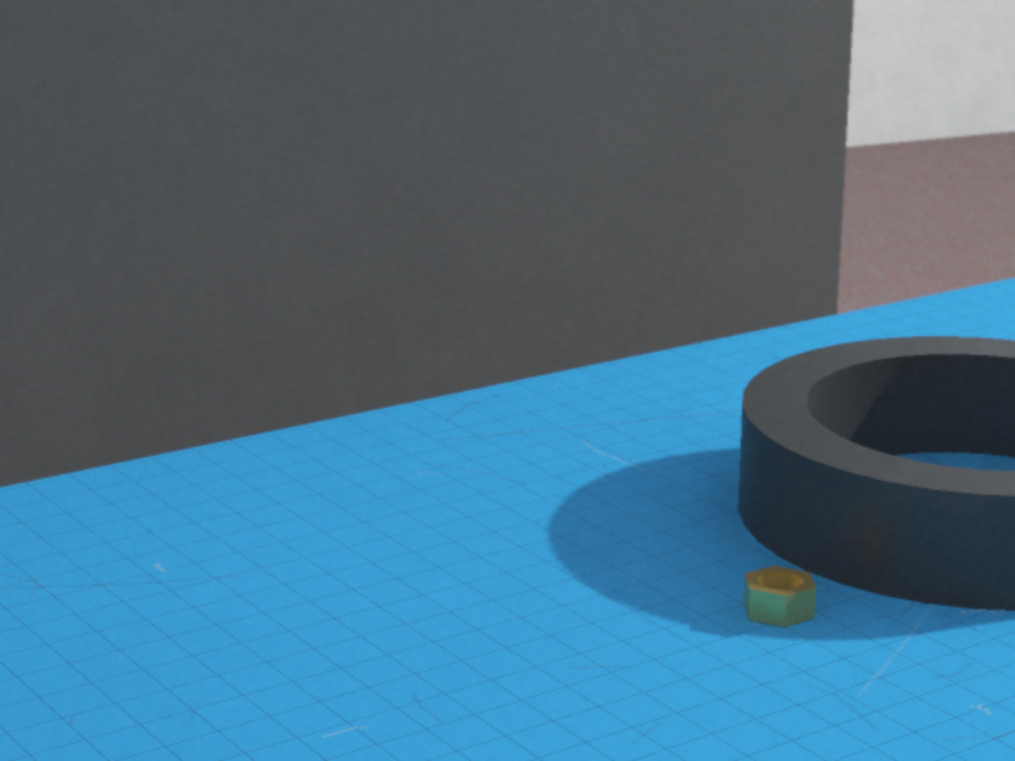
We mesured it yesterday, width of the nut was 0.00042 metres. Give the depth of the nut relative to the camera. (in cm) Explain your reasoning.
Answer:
0.00042 metres can't be right, so I'll go by the picture.
True span: about 1.3 cm
Edges: (744, 596), (814, 596)
Span in the image = 814 - 744 = 70 px
Focal length: about 2240 px
Depth = focal length * true span / span in the image = 2240 * 1.3 / 70 = 41.6 cm
